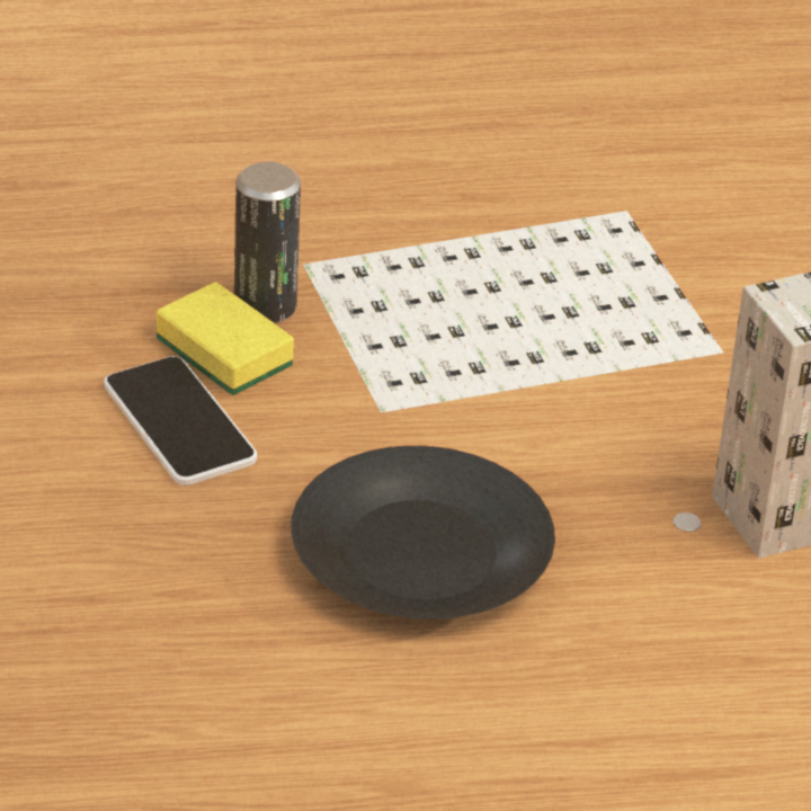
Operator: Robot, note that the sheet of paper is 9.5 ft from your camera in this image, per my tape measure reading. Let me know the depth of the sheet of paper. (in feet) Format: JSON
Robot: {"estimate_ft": 9.5}
